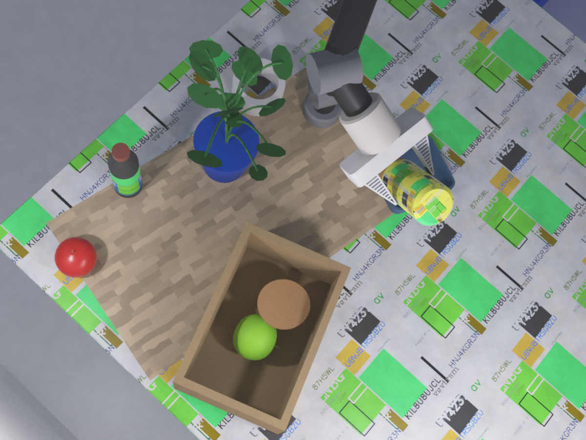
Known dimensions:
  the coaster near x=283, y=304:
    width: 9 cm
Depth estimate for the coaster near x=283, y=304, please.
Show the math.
True size = 9.0 cm (given)
Opposite edges: (257, 304), (309, 304)
Apparent size = 309 - 257 = 52 px
Focal length ≈ 800 px
Distance = focal length · true size / apparent size = 800 · 9.0 / 52 = 138.5 cm
